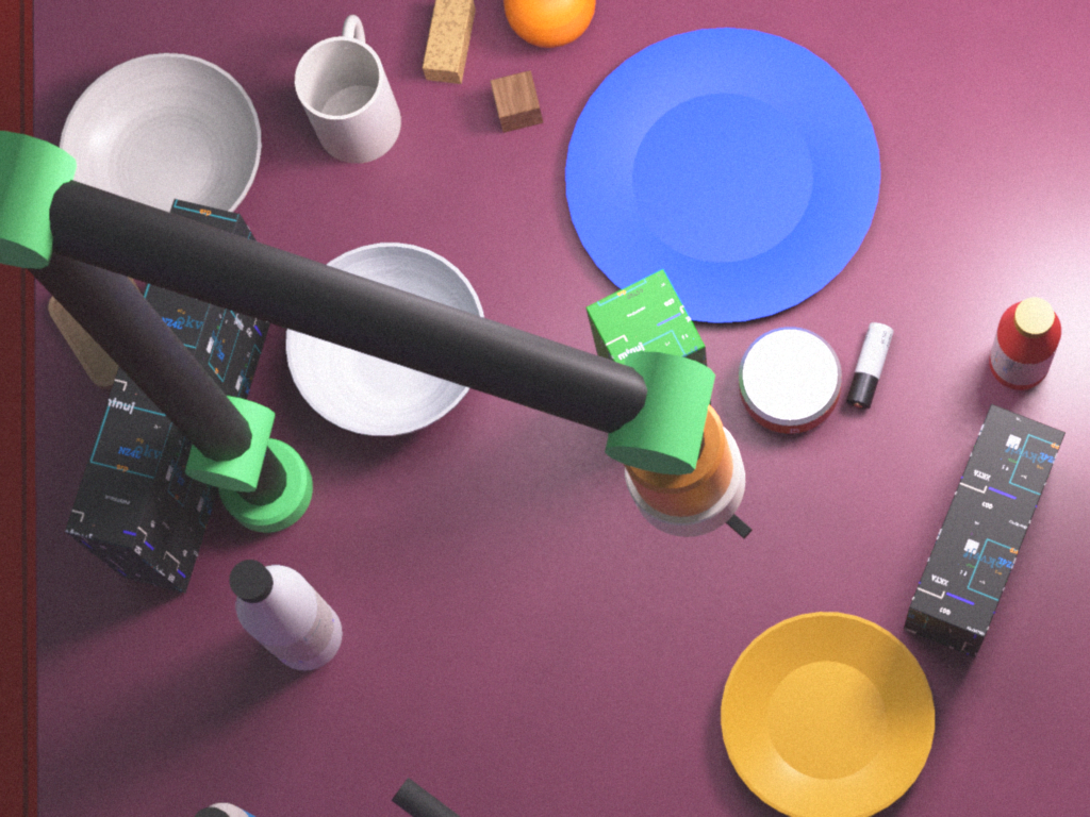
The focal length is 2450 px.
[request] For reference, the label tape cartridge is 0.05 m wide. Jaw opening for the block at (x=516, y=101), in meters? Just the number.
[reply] 0.04
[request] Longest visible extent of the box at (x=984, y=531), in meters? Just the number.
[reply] 0.19
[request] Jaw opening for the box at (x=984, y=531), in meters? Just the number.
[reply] 0.06
